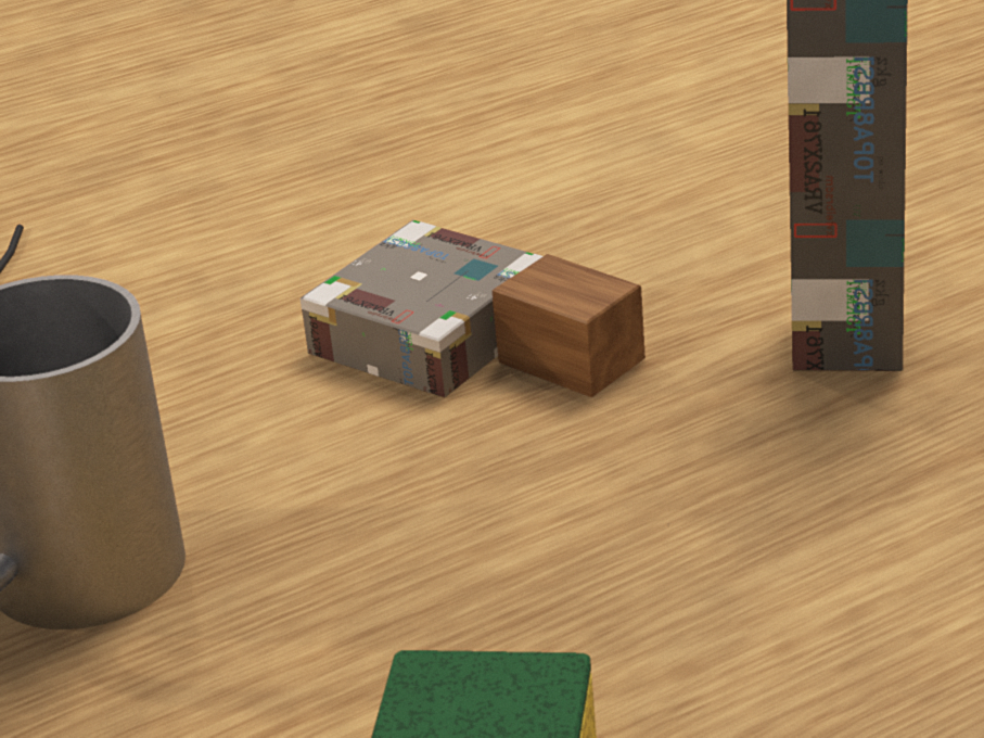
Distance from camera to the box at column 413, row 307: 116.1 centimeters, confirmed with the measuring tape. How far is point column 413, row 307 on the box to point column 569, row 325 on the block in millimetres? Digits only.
84
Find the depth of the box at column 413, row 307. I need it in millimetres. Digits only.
1161
